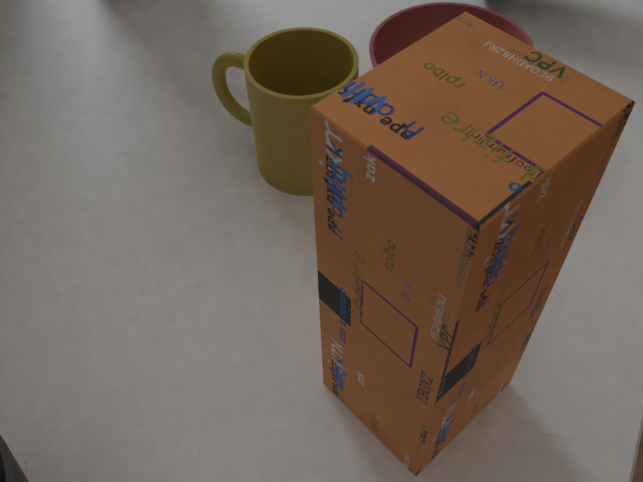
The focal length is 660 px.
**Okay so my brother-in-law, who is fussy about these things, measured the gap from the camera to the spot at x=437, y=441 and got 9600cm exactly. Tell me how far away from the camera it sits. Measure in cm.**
It looks closer to 32.1cm, so I'd double-check that 9600cm.

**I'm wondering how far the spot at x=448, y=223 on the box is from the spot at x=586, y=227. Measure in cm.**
About 28.3cm.

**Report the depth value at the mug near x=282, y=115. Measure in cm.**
About 40.3cm.

